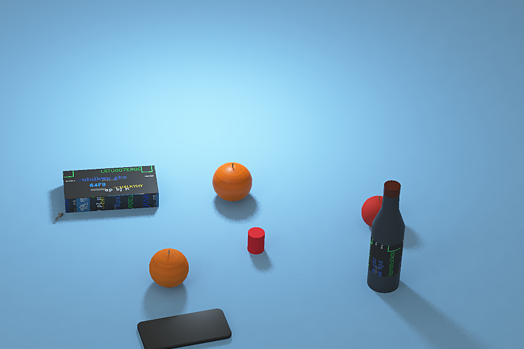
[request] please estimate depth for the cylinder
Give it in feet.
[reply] 10.5 feet.
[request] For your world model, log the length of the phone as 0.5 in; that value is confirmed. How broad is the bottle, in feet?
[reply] 0.2 feet.
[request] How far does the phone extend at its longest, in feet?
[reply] Roughly 0.5 feet. The 0.5 in figure must have the wrong number or unit.
